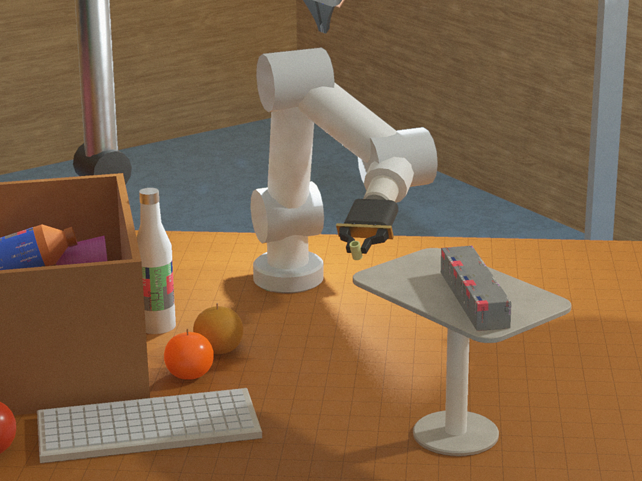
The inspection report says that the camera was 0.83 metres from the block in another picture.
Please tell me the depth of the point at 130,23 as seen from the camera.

Roughly 5.81 metres.

